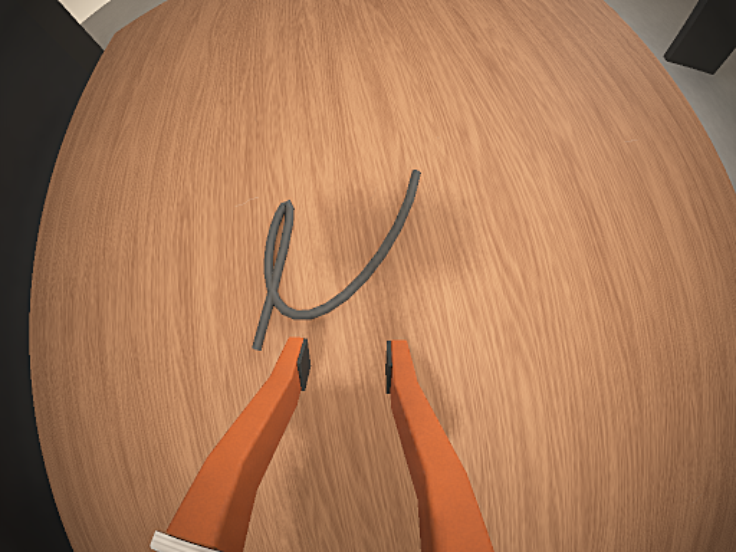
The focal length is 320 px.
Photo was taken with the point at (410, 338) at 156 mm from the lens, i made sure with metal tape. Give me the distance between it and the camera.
The depth is 156 mm.

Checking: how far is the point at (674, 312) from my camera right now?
That's 137 mm.

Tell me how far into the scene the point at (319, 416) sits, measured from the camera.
152 mm from the camera.

